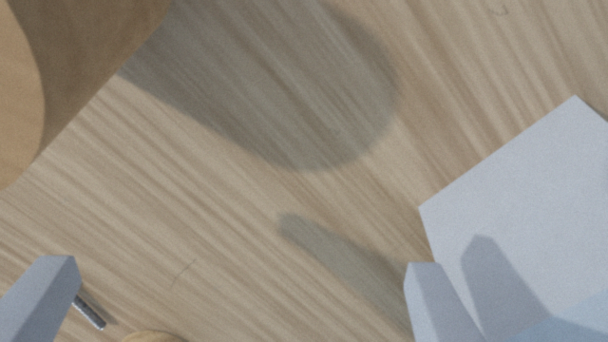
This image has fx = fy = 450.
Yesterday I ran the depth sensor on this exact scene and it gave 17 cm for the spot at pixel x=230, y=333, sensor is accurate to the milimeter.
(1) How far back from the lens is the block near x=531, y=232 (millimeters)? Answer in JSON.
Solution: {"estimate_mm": 100}
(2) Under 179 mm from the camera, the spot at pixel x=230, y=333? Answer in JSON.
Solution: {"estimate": true}
